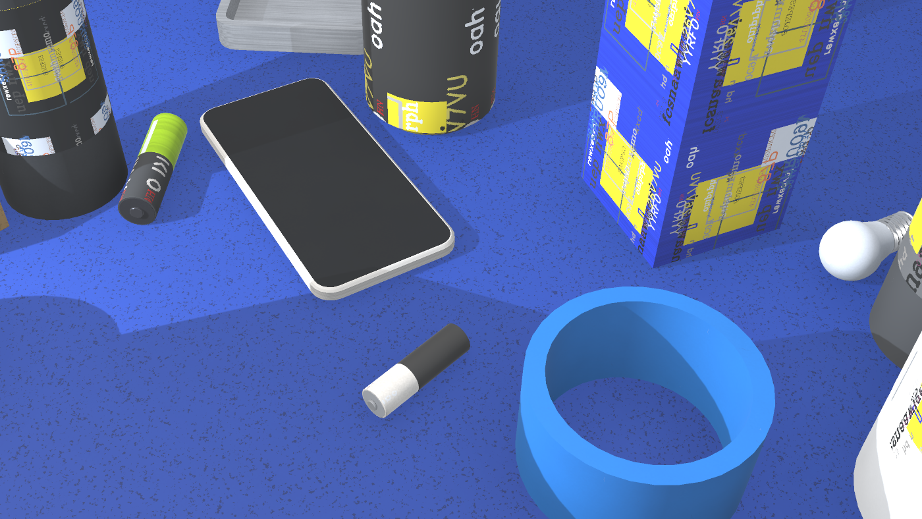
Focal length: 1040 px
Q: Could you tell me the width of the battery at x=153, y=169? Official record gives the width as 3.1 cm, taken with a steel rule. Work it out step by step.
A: True size = 3.1 cm (your figure)
There's nothing to calculate: the width is 3.1 cm.
